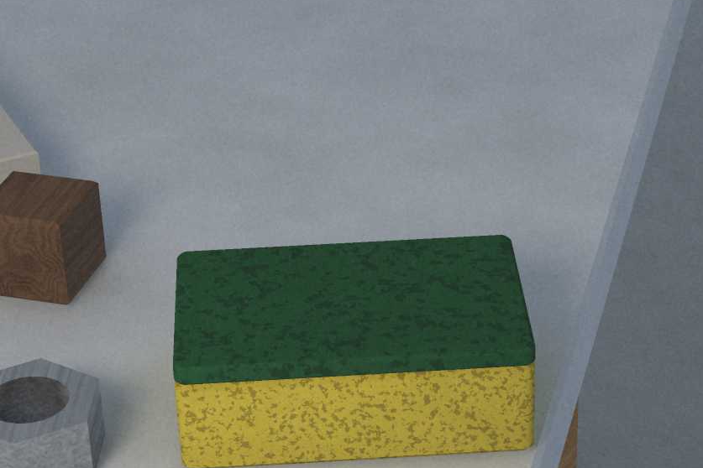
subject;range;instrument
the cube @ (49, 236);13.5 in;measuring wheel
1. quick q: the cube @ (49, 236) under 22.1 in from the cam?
Yep.
